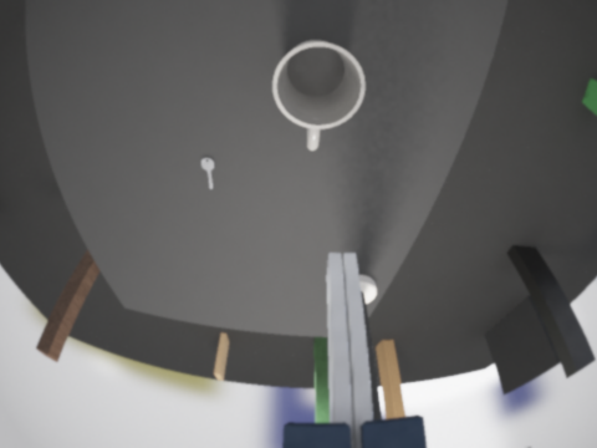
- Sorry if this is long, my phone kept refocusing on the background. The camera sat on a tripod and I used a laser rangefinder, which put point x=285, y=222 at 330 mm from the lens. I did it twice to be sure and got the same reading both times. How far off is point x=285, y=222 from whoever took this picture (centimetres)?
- 33cm
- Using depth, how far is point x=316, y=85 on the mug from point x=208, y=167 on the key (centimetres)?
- 14.5cm
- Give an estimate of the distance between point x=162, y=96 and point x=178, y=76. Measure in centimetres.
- 2.9cm
